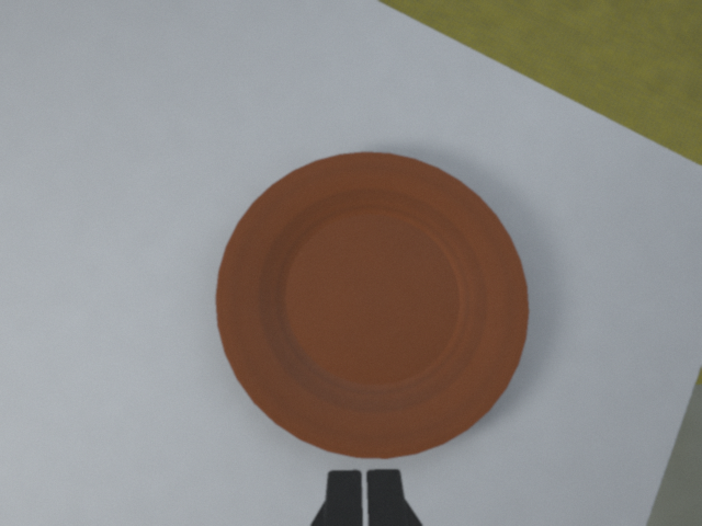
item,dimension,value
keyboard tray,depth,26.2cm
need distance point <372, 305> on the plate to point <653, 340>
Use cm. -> About 21.4 cm.
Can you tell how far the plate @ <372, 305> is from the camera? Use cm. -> About 37.6 cm from the camera.
